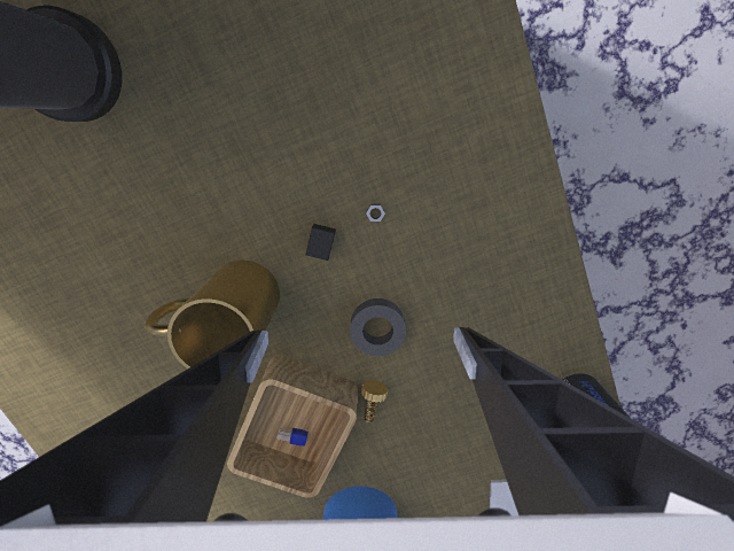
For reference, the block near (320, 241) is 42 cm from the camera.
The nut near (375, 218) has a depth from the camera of 42.5 cm.
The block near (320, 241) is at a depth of 42 cm.
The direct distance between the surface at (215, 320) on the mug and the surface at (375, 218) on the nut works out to 19.1 cm.
